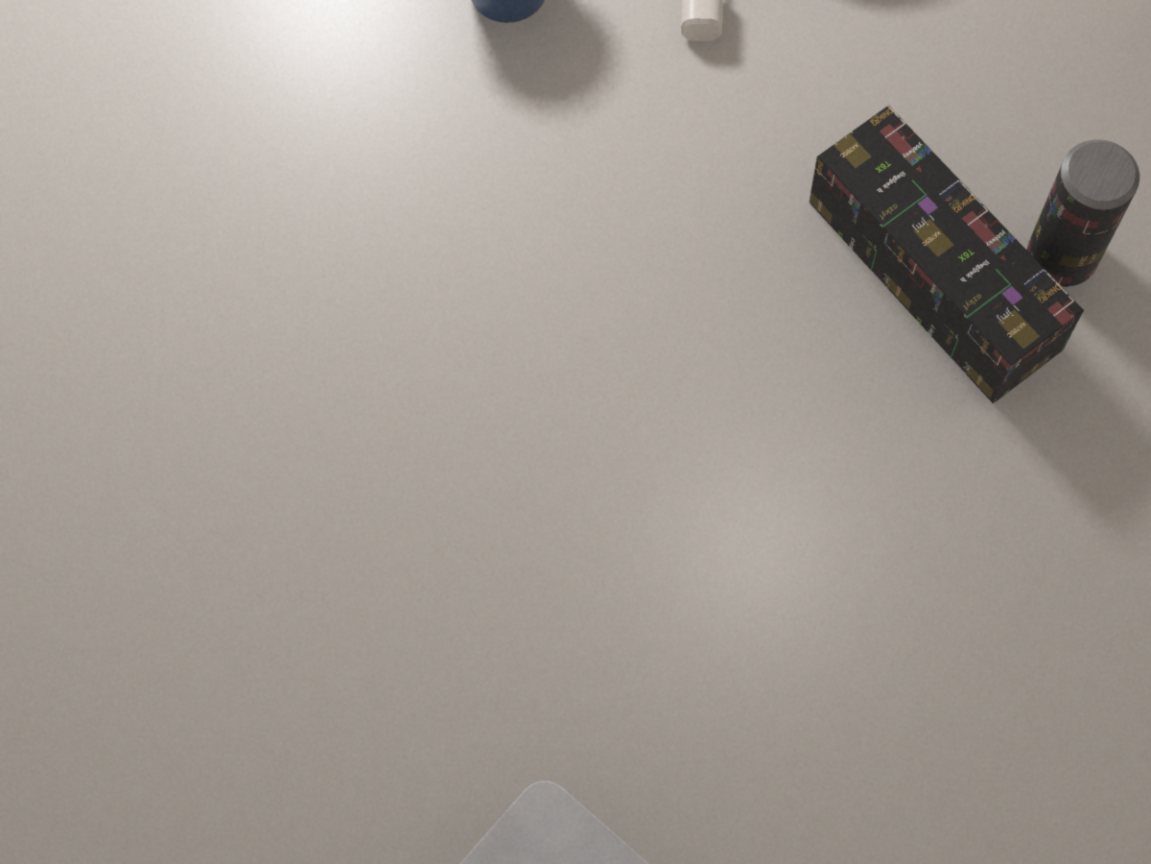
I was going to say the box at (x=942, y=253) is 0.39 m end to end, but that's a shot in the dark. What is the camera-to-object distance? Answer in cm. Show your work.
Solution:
Physical span: about 21.7 cm
Edge pixels: (840, 140), (1044, 364)
Span in pixels = sqrt((1044 - 840)^2 + (364 - 140)^2) = 303 px
Focal length: about 1920 px
Depth = focal length * physical span / span in pixels = 1920 * 21.7 / 303 = 137.5 cm
